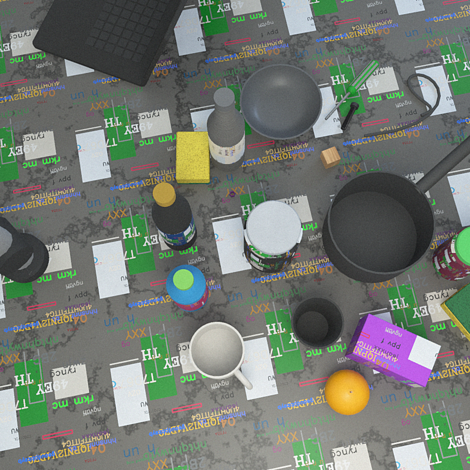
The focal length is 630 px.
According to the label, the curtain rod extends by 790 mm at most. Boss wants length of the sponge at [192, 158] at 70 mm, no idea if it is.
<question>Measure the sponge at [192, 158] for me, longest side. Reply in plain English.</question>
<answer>The overall length of the sponge at [192, 158] works out to 92 mm.</answer>
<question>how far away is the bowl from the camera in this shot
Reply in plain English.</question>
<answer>In camera coordinates, the bowl has a depth of 1140 mm.</answer>
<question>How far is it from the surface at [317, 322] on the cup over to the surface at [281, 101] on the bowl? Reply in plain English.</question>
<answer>A straight line from the surface at [317, 322] on the cup to the surface at [281, 101] on the bowl would be 404 mm long.</answer>
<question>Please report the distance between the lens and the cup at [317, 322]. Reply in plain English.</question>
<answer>The distance from the camera to the cup at [317, 322] is 1041 mm.</answer>
